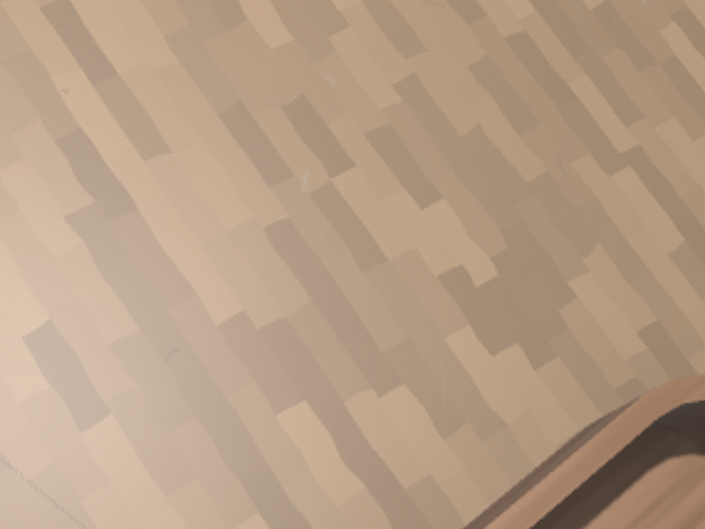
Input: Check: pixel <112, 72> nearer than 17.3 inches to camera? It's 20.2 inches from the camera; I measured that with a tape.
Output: No
